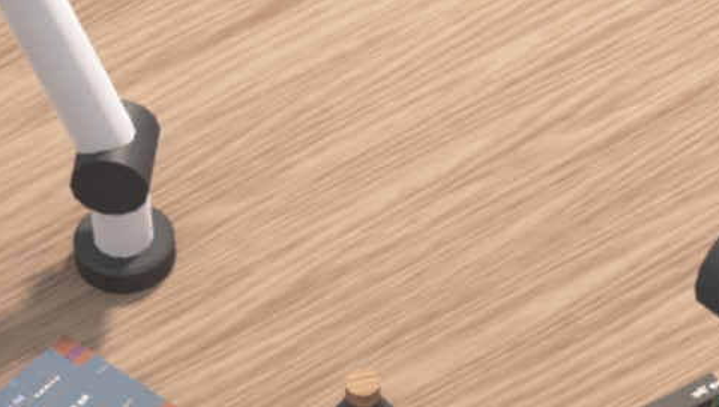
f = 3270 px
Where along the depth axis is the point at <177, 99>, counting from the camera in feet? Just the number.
11.3

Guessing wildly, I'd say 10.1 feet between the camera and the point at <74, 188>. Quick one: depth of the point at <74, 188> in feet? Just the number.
10.4

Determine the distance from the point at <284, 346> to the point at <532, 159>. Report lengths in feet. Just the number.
1.2

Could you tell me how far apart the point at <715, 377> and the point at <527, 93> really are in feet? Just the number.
1.6

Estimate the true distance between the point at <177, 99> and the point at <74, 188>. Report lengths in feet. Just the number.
1

